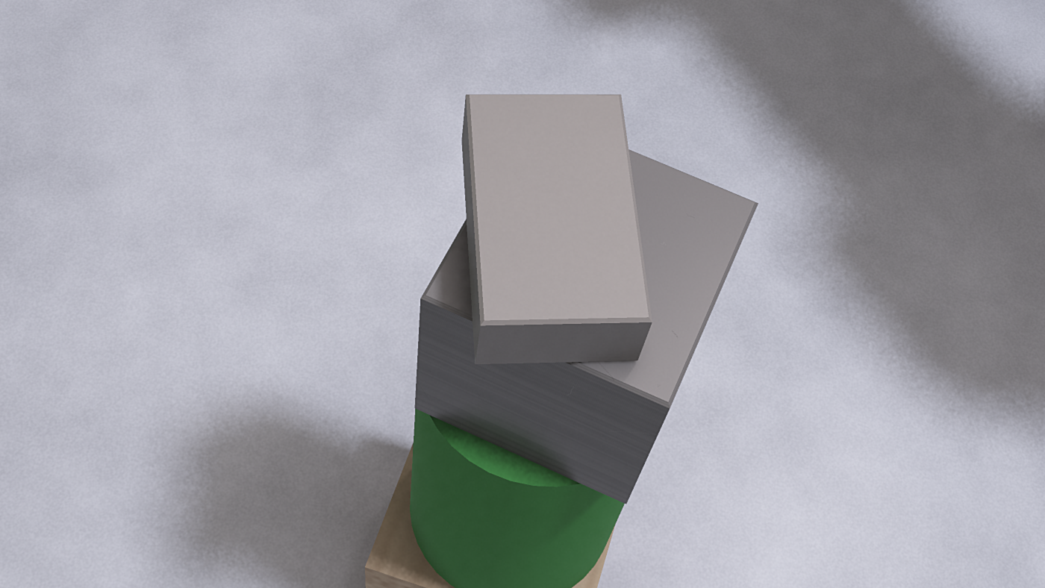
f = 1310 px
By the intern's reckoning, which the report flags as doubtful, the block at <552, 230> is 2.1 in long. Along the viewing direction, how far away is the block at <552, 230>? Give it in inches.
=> 7.5 in
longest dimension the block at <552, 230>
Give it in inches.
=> 1.6 in
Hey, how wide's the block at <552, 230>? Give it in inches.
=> 1 in
